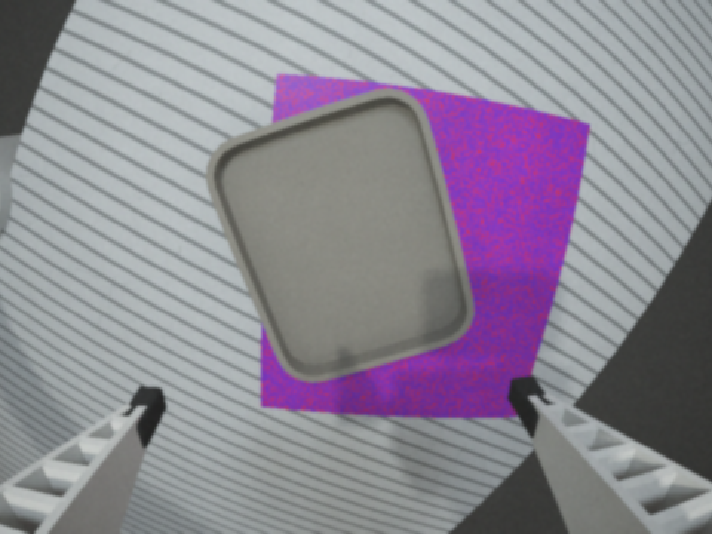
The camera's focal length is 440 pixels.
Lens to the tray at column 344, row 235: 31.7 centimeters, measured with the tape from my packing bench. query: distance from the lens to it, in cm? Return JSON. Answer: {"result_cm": 31.7}
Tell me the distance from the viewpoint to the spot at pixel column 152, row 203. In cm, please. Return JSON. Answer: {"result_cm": 30.6}
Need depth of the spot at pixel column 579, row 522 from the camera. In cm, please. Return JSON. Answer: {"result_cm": 6.6}
